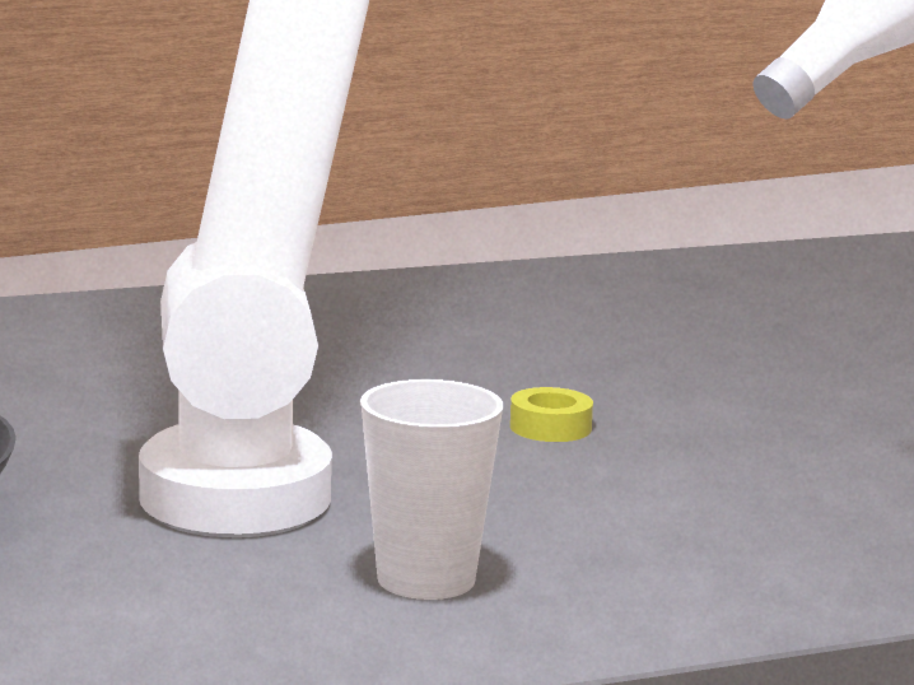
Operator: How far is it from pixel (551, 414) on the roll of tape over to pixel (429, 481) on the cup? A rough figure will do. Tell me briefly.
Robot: Somewhere around 27 cm.
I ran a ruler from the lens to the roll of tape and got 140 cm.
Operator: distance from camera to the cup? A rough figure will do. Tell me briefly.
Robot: Depth: 114 cm.
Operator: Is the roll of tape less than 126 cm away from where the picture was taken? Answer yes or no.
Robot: no
